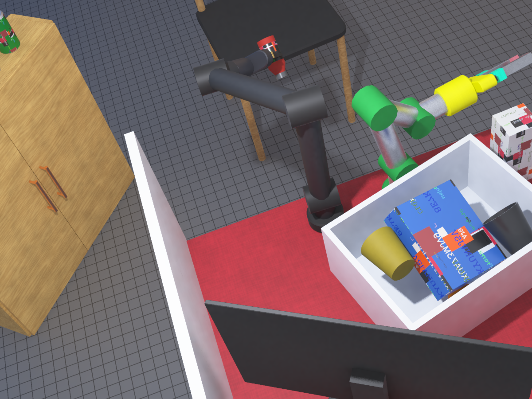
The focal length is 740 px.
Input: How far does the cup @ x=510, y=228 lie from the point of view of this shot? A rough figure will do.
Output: About 1.5m
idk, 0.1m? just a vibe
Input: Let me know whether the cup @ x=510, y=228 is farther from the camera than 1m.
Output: Yes
